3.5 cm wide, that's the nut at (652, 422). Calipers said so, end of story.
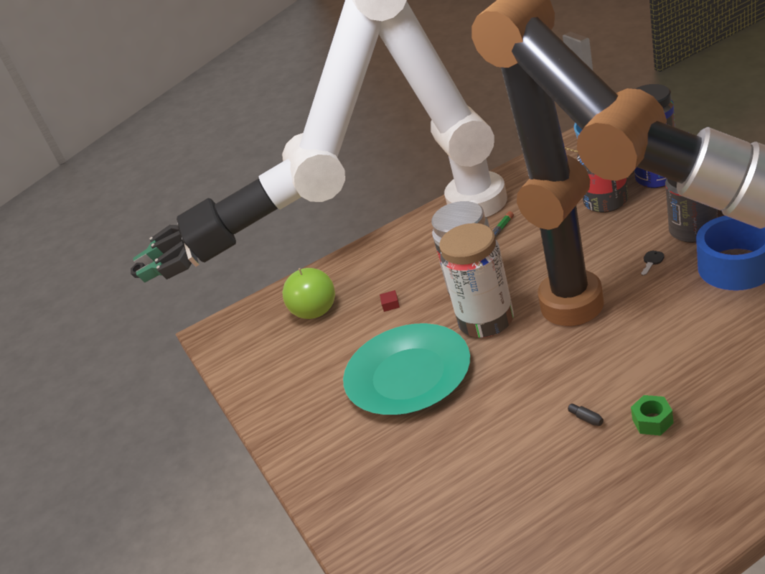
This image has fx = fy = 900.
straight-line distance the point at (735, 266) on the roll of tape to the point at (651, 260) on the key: 10.4 cm.
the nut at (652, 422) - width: 3.5 cm.
